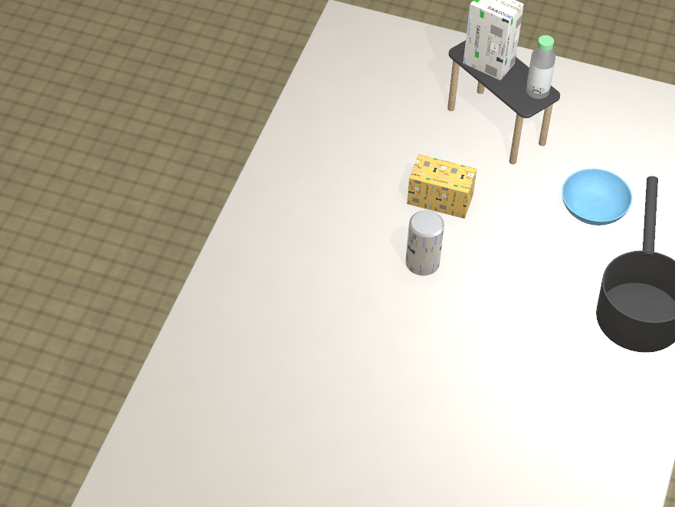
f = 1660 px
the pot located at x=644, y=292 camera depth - 3.18 m
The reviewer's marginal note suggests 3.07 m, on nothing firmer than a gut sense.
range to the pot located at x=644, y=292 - 3.18 m
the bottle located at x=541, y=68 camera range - 3.23 m
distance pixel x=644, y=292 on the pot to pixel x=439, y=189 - 0.44 m
